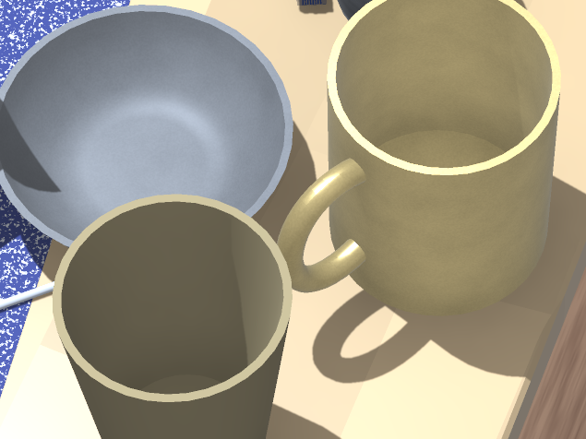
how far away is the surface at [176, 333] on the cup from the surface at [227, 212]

7.9 cm

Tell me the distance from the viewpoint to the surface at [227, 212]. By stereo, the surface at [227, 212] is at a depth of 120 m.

I think there's been a mix-up: it looks like 116.7 cm, not 120 m.

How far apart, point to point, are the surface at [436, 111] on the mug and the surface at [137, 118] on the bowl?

11.5 cm

